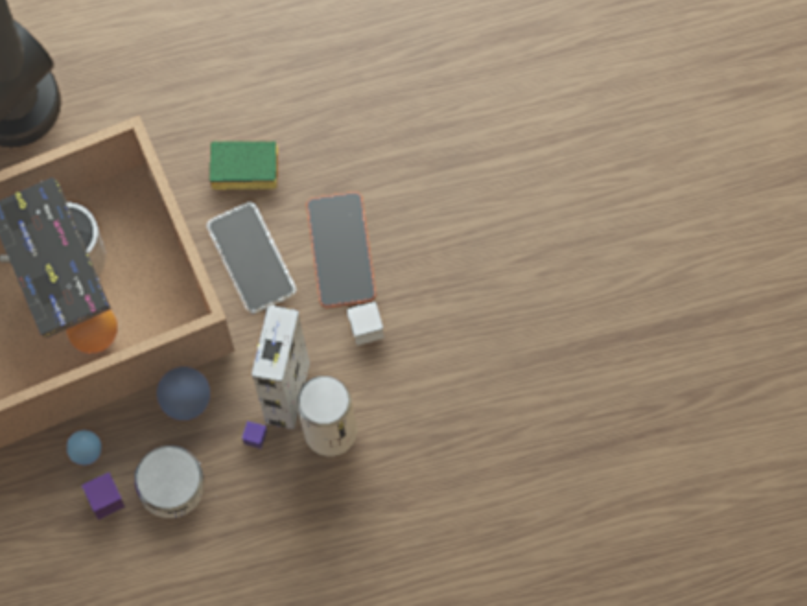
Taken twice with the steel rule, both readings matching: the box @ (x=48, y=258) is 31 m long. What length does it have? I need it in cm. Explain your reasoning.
31 m can't be right, so I'll go by the picture.
Depth ≈ 377.4 cm
Edge pixels: (21, 192), (76, 323)
Apparent span = √((76 - 21)² + (323 - 192)²) = 142 px
Focal length ≈ 3030 px
Real span = depth × apparent span / focal length = 377.4 × 142 / 3030 = 17.7 cm
